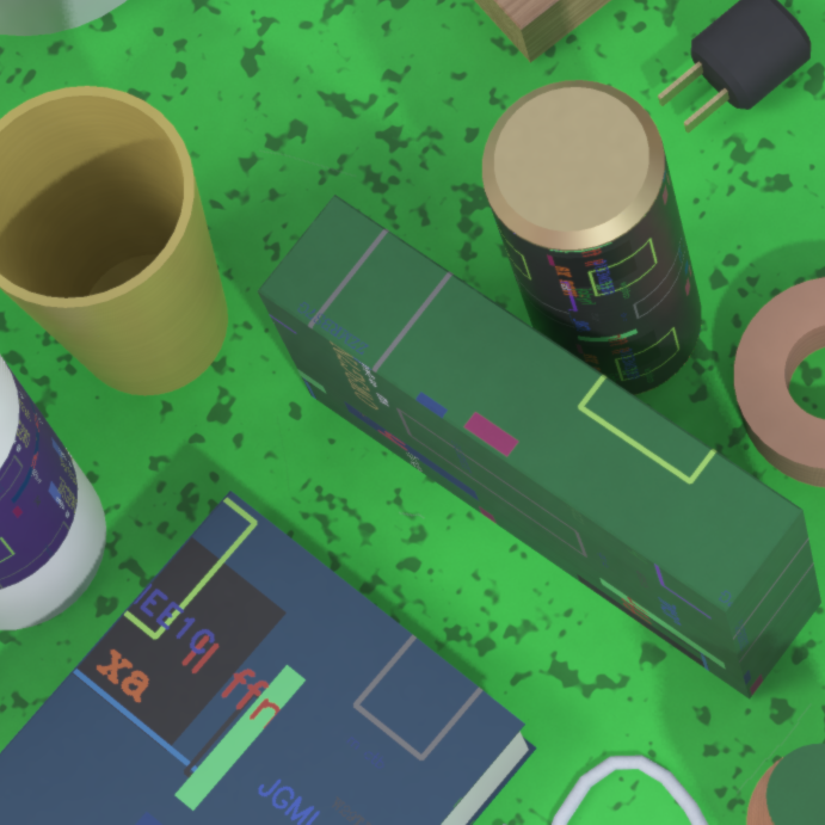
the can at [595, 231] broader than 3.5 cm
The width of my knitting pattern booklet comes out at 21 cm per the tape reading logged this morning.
yes
